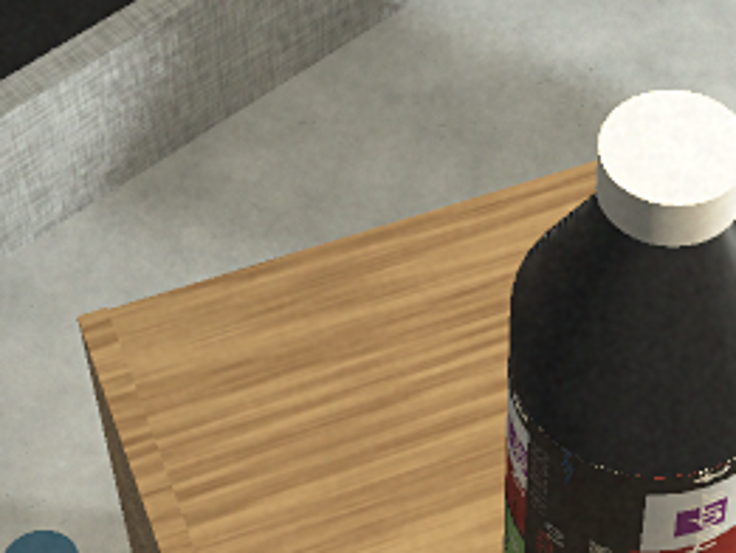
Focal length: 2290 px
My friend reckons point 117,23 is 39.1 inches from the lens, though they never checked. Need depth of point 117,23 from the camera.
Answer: The distance between the lens and point 117,23 is 46.1 inches.
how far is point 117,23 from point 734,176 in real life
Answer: In the real scene, point 734,176 and point 117,23 are separated by 29.9 inches, point to point.
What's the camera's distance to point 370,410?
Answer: Relative to the camera, point 370,410 sits at a depth of 24.9 inches.
